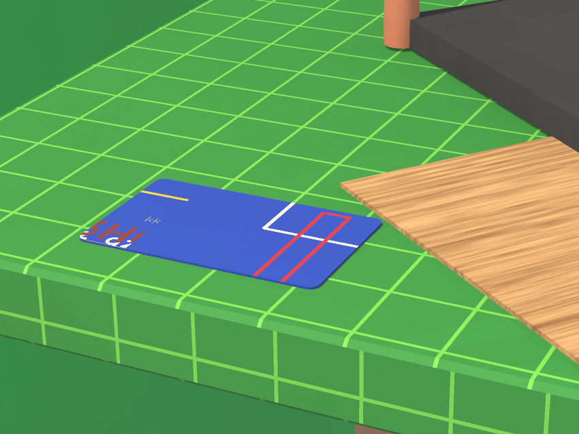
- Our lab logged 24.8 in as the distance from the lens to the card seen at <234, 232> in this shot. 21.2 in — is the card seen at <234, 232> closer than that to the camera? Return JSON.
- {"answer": false}
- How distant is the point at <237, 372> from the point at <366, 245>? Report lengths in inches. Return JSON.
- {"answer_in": 3.1}
